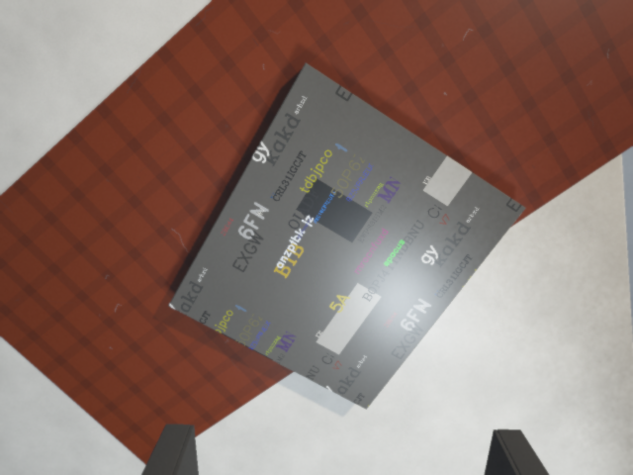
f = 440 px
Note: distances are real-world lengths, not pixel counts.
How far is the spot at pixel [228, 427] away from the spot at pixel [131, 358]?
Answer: Looks like 117 mm.
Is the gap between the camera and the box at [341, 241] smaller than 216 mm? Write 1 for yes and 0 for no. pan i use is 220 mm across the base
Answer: 0
